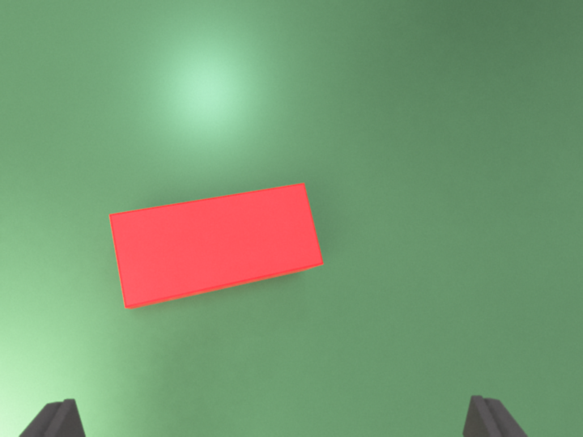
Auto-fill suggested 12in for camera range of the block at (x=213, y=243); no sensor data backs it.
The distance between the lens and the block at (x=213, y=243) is 9.4in.
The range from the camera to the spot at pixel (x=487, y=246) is 13in.
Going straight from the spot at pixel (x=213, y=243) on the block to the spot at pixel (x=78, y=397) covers 4.4in.
